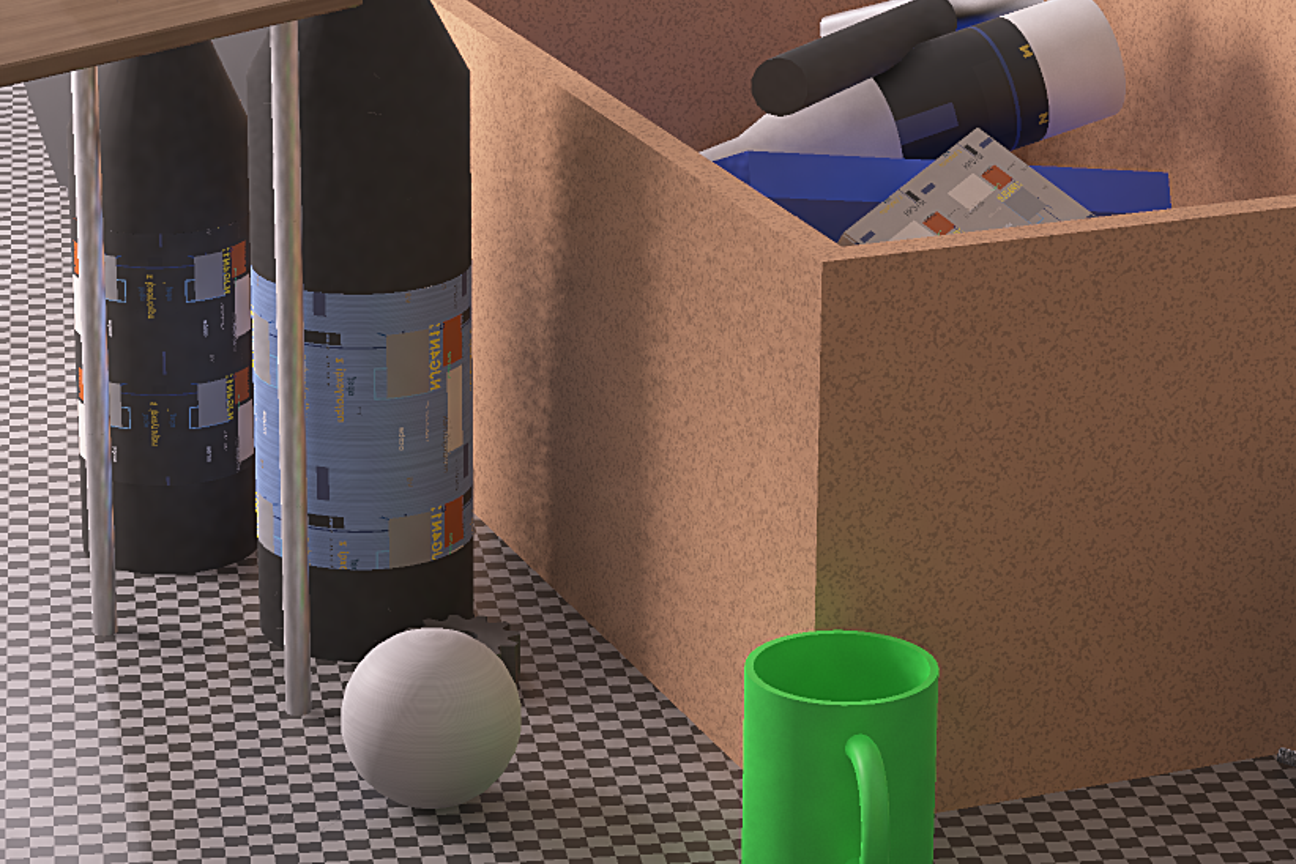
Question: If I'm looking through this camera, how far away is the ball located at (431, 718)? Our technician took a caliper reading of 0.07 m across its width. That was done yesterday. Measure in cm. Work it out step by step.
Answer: Physical size = 7.0 cm (given)
Edge pixels: (368, 780), (494, 654)
Apparent size = √((494 − 368)² + (780 − 654)²) = 178 px
Focal length ≈ 4280 px
Depth = focal length × physical size / apparent size = 4280 × 7.0 / 178 = 168.3 cm
